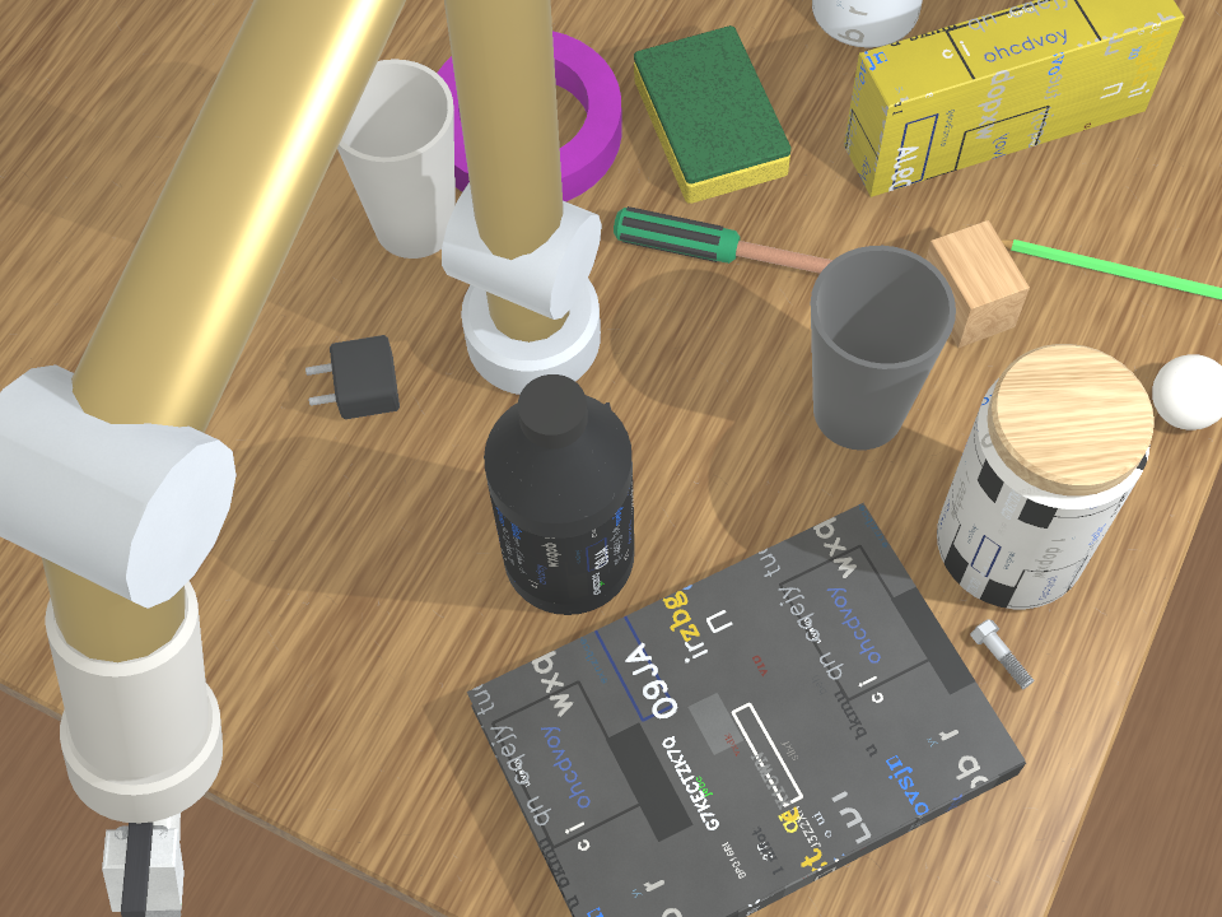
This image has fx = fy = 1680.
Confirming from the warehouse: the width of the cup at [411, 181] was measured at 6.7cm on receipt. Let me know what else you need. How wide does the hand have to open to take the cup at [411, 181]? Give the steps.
True size = 6.7 cm (your figure)
There's nothing to calculate: the width is 6.7 cm.
